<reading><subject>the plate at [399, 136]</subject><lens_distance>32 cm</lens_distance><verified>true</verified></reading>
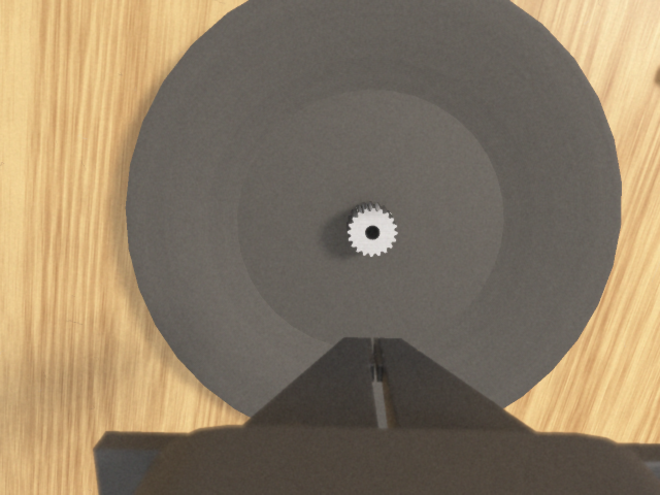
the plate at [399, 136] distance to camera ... 32 cm
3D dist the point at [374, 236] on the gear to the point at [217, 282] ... 11 cm
